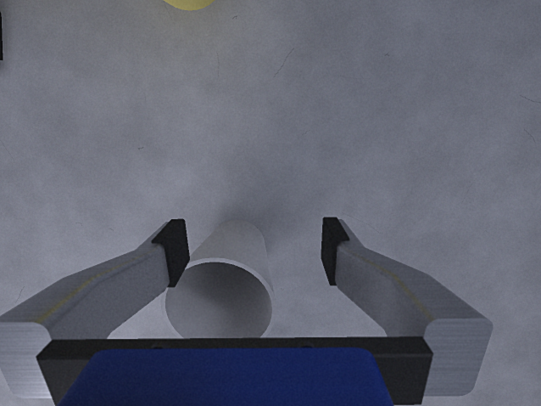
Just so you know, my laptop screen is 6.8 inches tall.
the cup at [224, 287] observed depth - 9.7 inches
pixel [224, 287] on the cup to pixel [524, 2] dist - 13 inches
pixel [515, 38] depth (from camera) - 8.3 inches
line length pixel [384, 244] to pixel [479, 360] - 8.1 inches
